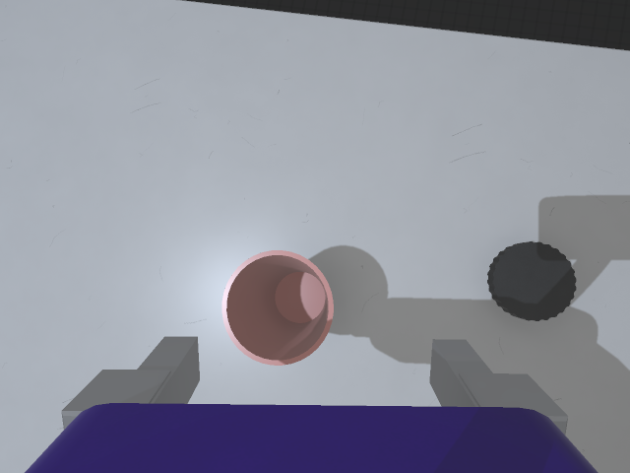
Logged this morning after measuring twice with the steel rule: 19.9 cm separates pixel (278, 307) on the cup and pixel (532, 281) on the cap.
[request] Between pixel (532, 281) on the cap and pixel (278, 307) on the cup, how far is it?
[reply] 19.9 cm
